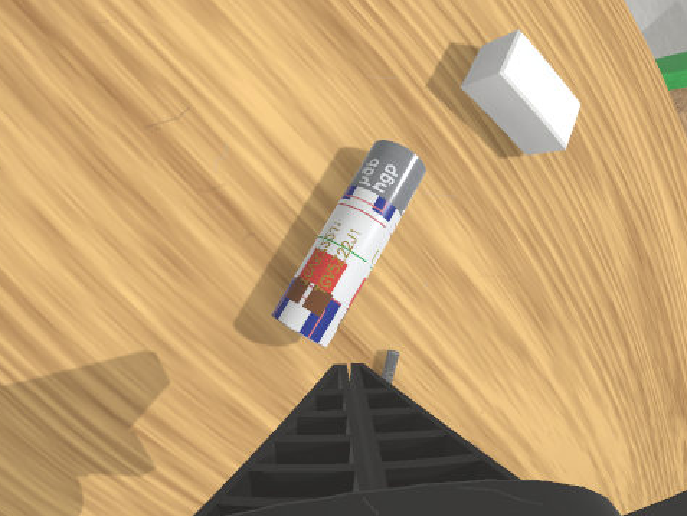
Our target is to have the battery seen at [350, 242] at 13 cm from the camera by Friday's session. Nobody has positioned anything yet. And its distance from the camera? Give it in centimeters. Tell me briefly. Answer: Approximately 13.5 cm.
